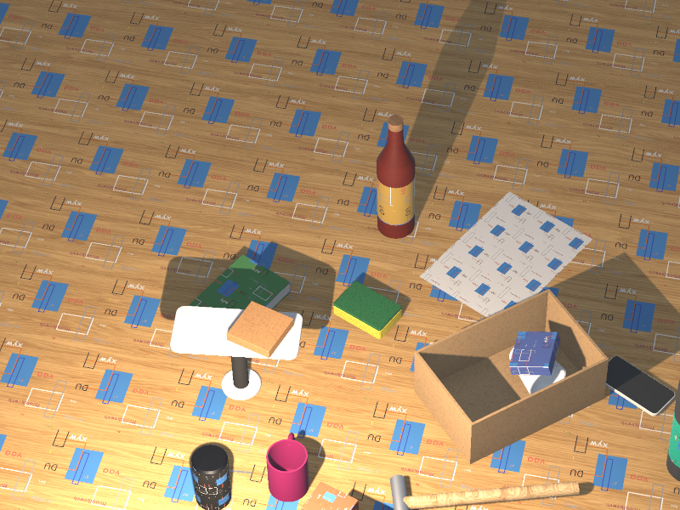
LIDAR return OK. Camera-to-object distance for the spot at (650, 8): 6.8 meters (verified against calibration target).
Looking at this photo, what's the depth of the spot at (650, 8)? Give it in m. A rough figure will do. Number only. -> 6.8
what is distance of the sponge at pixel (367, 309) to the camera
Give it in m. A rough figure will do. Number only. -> 6
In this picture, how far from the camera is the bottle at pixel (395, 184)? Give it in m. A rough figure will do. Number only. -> 6
